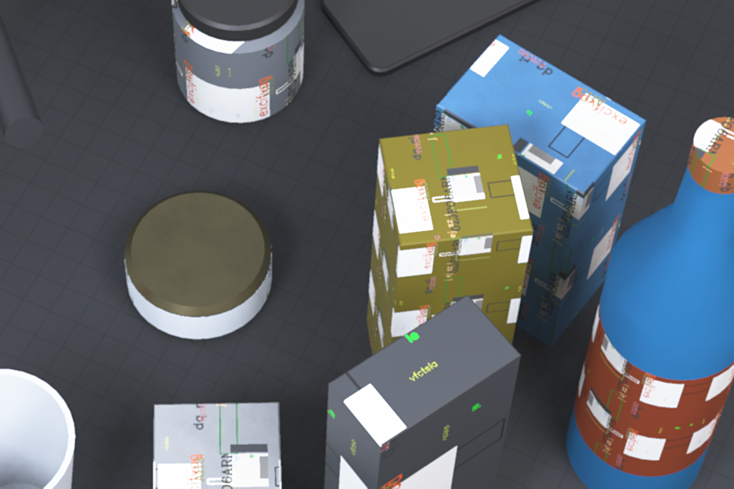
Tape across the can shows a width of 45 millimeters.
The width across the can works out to 45 millimeters.
